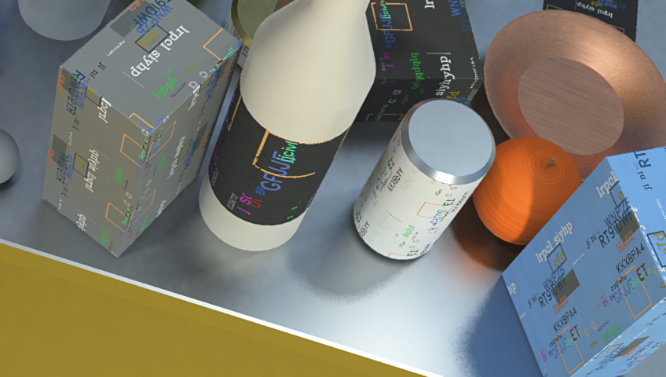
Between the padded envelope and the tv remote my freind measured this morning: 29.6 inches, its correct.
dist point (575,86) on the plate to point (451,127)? 9.4 inches
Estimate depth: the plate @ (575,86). 40.3 inches
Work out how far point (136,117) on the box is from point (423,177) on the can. 7.8 inches
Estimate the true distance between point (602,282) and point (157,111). 12 inches
